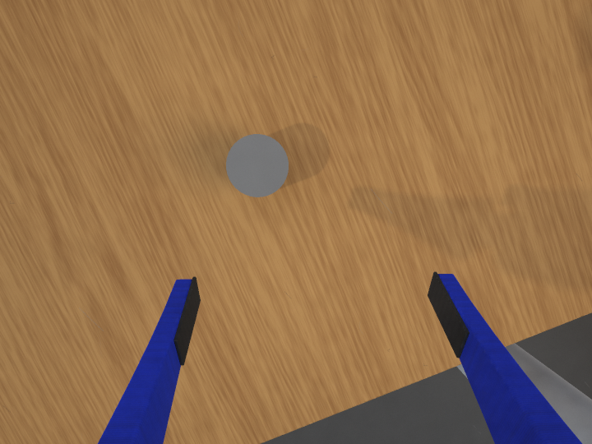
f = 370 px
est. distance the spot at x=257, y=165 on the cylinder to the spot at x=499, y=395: 13.5 cm
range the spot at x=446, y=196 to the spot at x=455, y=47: 8.4 cm
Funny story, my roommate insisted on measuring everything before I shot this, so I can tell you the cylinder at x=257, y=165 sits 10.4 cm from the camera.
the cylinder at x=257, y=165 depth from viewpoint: 10.4 cm
